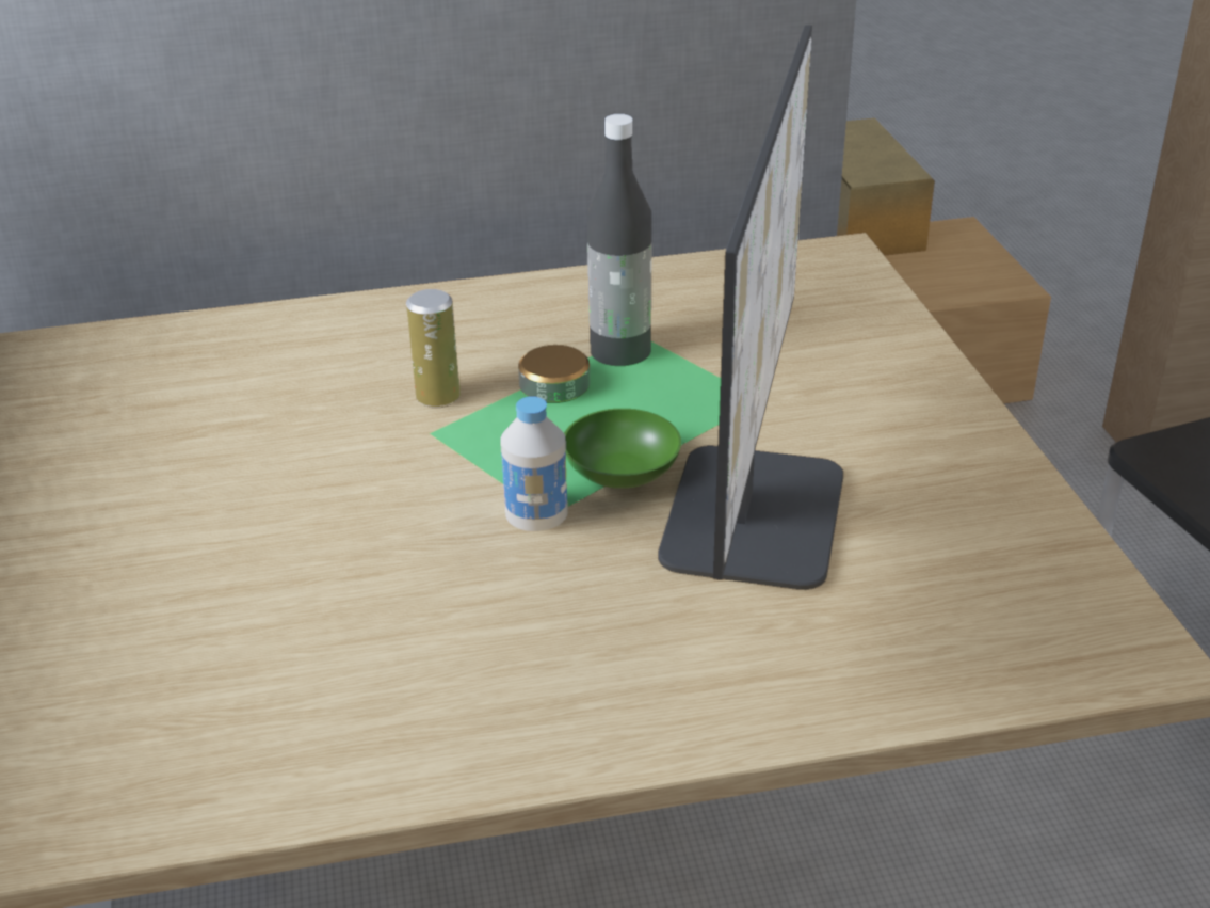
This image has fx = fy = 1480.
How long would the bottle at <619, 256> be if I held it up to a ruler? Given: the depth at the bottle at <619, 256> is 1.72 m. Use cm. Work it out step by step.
Depth ≈ 172.0 cm (your figure)
Opposite edges: (619, 114), (619, 365)
Apparent size = 365 - 114 = 251 px
True size = depth · apparent size / focal length = 172.0 · 251 / 1480 = 29.2 cm
